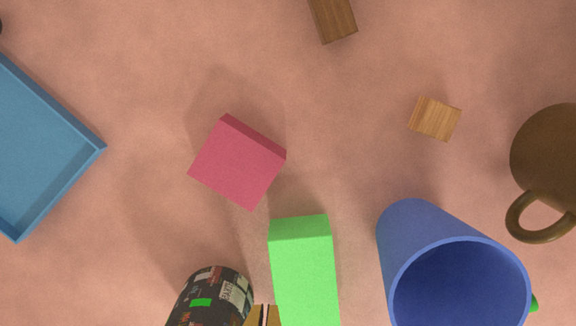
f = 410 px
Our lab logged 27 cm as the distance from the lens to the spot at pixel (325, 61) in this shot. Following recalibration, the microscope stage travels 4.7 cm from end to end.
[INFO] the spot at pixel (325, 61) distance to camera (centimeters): 27
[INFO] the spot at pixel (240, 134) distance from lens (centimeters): 25
